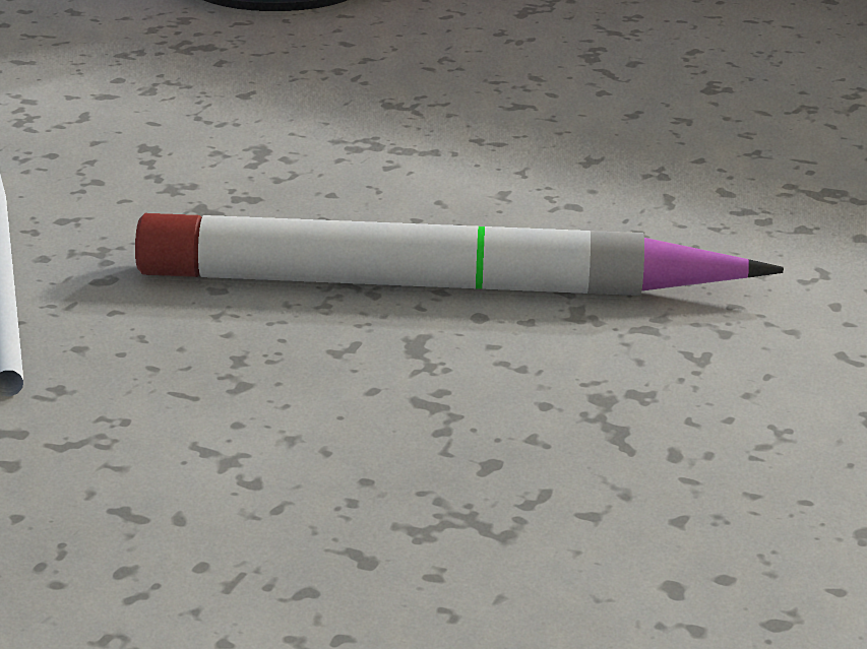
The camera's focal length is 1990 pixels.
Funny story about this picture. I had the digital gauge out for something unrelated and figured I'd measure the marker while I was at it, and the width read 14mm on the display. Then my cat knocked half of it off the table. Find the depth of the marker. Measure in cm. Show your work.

Real span ≈ 1.4 cm, as given
Edges: (457, 288), (460, 226)
Span in the image = √((460 − 457)² + (288 − 226)²) = 62 px
Depth = focal length × real span / span in the image = 1990 × 1.4 / 62 = 44.9 cm
